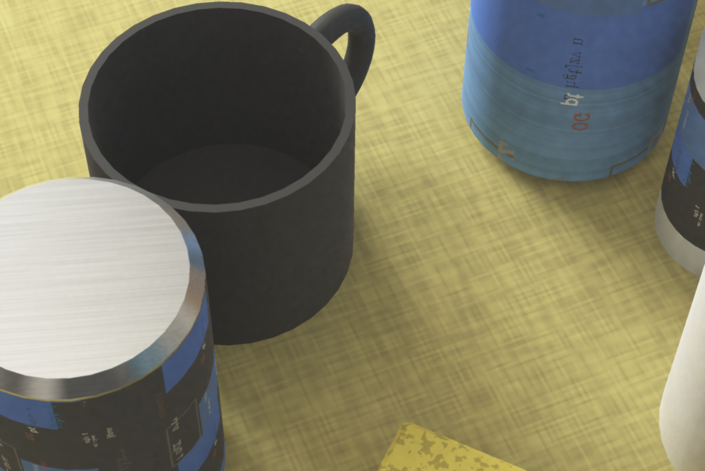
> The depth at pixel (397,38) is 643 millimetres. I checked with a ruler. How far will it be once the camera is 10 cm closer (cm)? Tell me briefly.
Going by the figure you gave, it's 54.3 cm.
